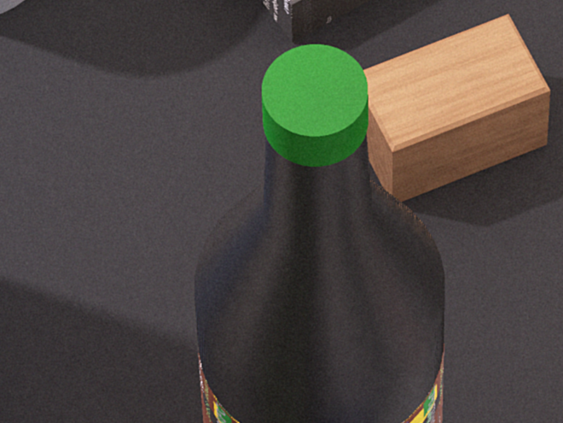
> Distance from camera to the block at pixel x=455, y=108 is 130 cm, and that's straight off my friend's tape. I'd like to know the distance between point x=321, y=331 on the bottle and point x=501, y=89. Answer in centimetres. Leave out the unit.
21
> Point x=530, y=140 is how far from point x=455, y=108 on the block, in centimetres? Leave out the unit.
3
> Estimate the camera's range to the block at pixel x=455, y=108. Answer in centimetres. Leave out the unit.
130
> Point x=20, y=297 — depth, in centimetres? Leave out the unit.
131
